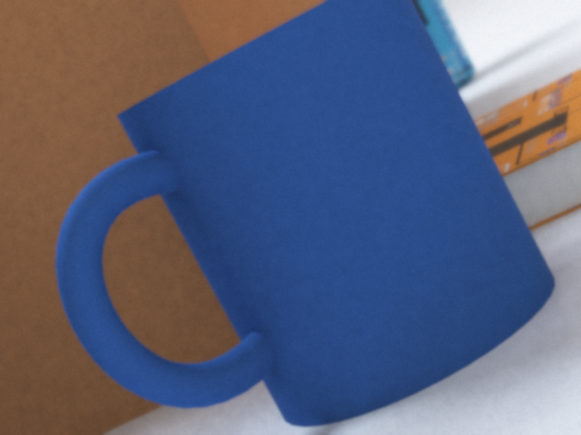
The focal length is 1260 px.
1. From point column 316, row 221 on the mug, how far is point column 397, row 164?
roughly 0.021 m
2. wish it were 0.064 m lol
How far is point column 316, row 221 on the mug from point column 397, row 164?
roughly 0.021 m
